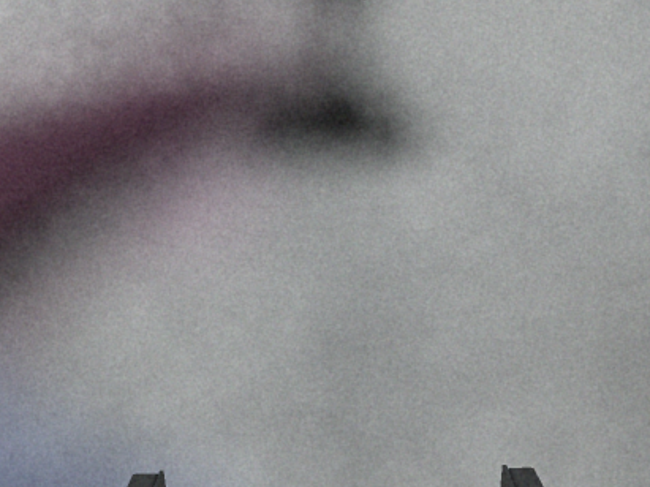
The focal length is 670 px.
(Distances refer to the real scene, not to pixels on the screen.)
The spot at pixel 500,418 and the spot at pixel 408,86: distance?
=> 13.7 cm
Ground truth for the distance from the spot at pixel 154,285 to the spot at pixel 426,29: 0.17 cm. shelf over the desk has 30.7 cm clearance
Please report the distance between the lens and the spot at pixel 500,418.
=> 26.6 cm
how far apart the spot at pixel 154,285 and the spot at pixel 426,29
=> About 13.1 cm, going by the photo. Is 0.17 cm a typo?
